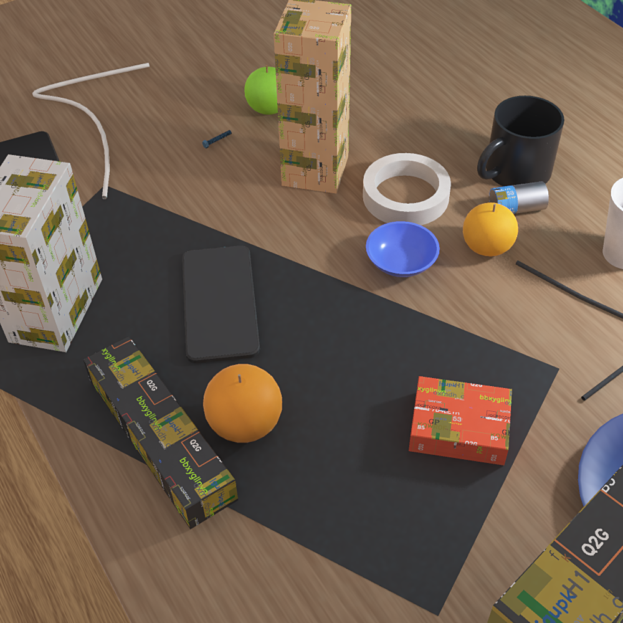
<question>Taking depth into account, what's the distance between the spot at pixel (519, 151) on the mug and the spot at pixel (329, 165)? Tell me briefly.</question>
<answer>The distance is about 220 mm.</answer>
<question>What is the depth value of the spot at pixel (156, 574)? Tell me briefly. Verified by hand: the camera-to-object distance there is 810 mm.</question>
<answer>No need to estimate: it's 810 mm.</answer>
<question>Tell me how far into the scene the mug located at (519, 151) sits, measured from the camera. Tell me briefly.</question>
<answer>Depth: 1077 mm.</answer>
